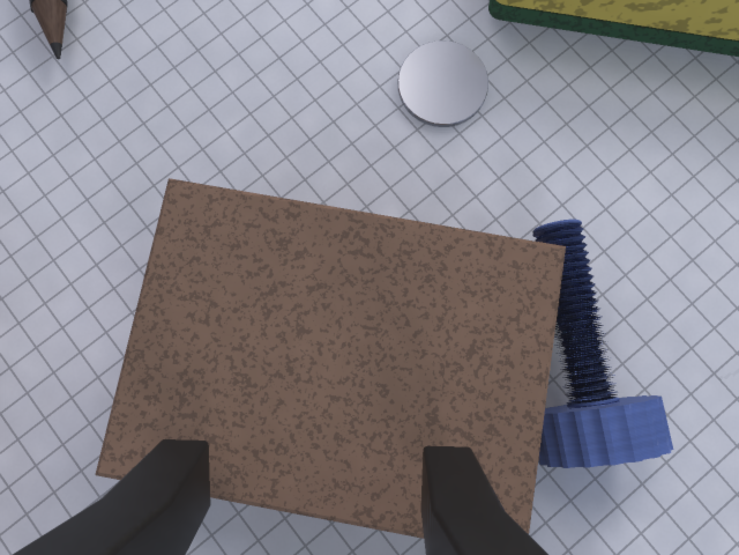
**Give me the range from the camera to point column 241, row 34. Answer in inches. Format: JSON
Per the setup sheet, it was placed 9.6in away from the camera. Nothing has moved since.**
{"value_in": 9.6}

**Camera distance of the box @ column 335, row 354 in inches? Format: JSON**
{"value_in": 6.3}

